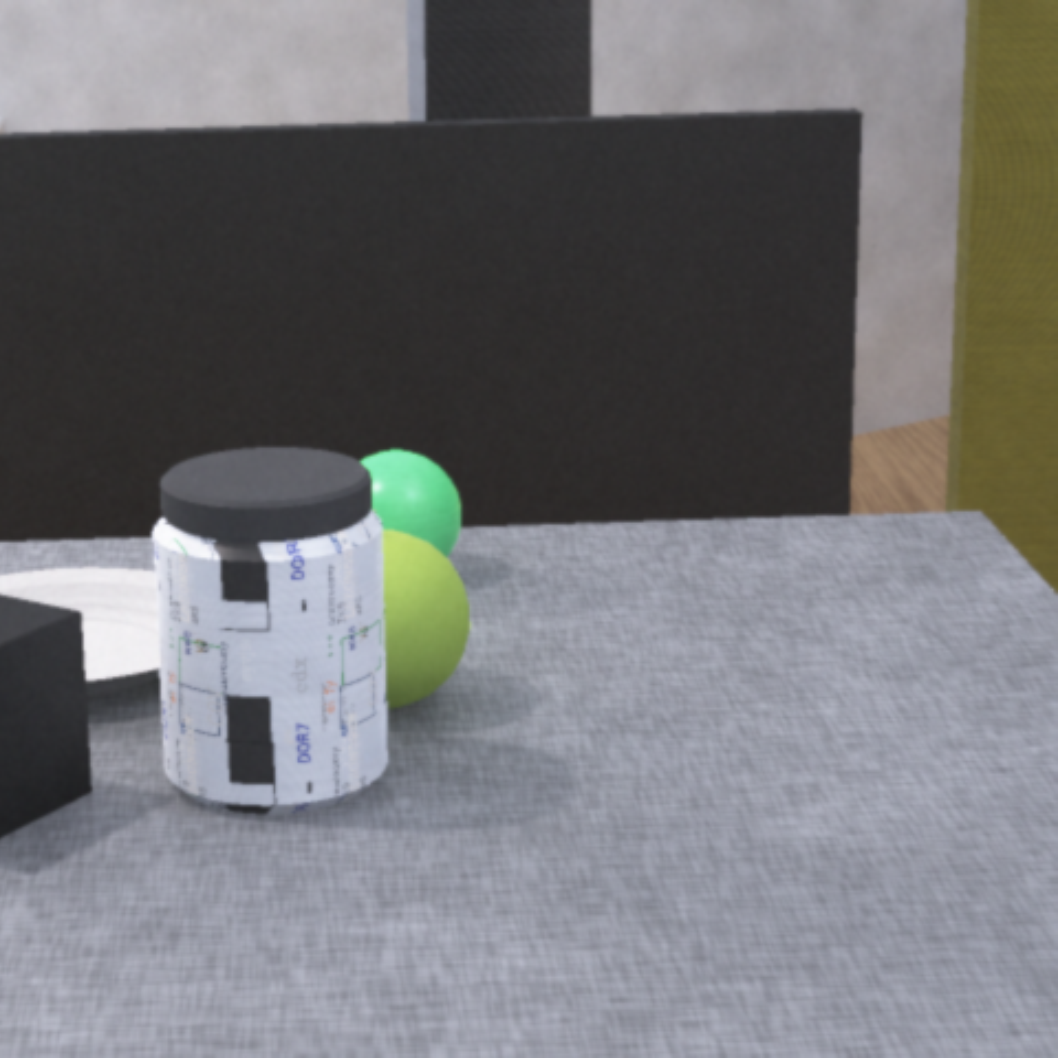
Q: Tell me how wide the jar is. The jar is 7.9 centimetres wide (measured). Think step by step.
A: Real size = 7.9 cm (from the question)
Answer: 7.9 cm
